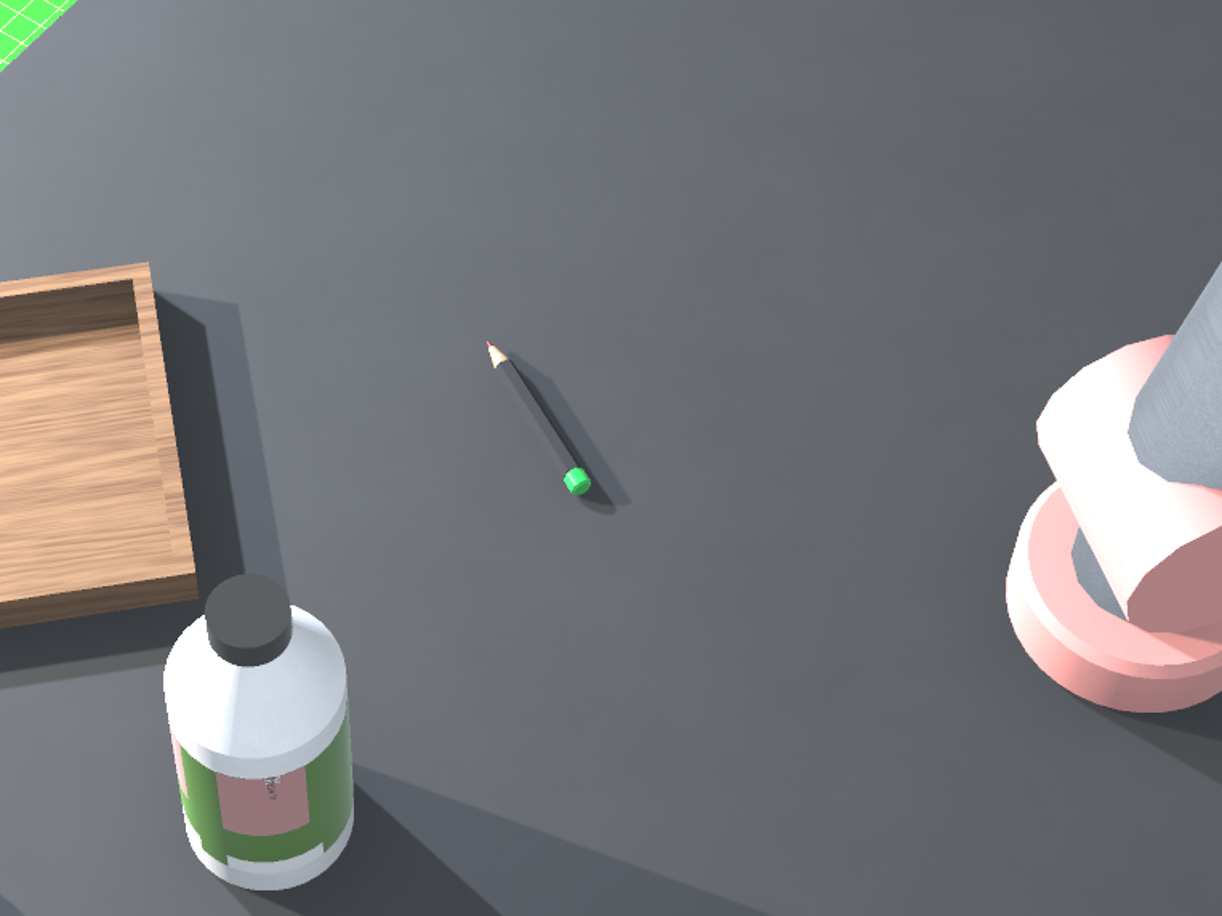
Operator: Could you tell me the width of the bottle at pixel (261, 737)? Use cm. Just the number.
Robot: 6.3
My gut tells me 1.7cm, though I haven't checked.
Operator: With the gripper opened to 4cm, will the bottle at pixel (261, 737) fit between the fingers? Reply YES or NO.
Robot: NO
